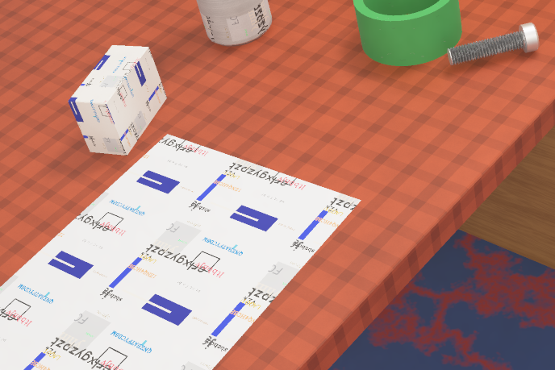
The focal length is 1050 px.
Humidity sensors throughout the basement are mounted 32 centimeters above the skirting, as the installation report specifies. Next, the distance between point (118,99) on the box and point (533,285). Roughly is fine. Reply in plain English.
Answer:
Measured in 3D, the distance from point (118,99) on the box to point (533,285) is 94 centimeters.
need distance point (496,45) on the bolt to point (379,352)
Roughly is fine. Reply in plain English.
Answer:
The 3D distance between point (496,45) on the bolt and point (379,352) comes to 80 centimeters.
